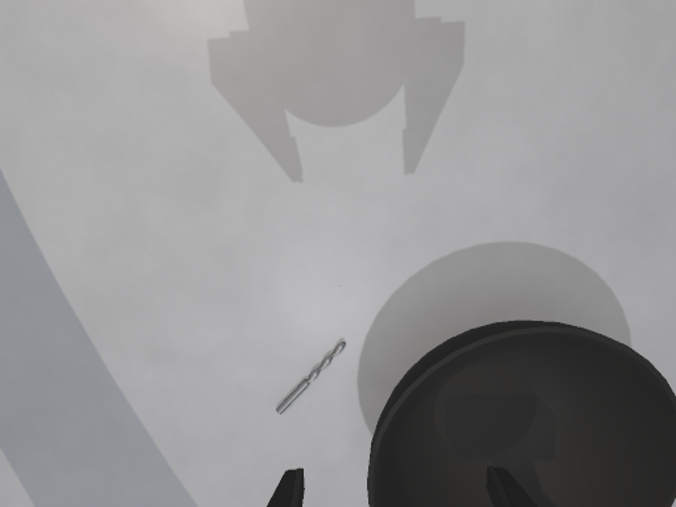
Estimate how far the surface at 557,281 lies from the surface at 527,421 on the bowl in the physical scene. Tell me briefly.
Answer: Around 102 mm, point to point.
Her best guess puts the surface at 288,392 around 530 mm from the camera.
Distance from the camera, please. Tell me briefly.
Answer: The depth is 298 mm.
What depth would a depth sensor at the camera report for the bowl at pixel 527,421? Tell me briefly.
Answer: About 307 mm.
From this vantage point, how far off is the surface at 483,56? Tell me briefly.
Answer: I'd estimate 252 mm.
